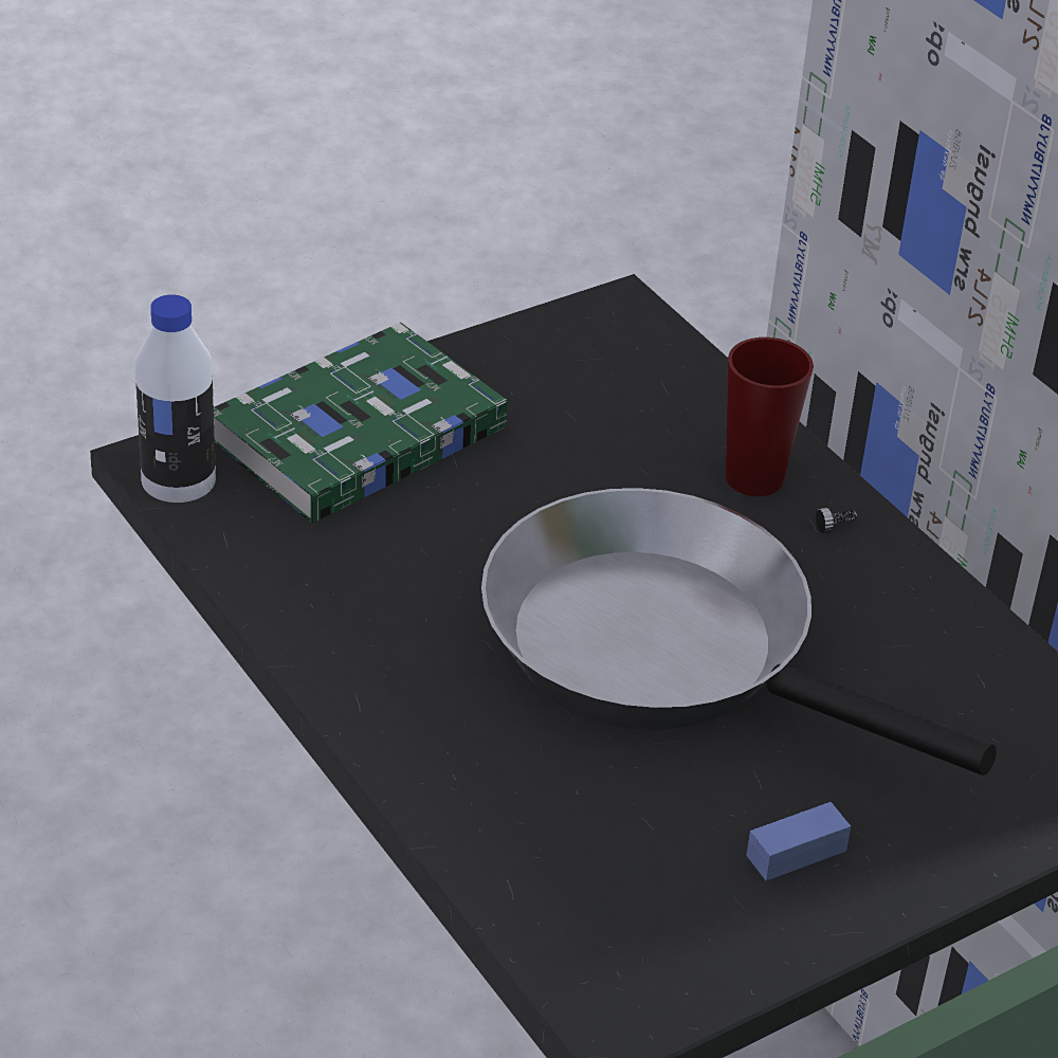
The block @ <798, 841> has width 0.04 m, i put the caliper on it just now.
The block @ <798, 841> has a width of 0.04 m.
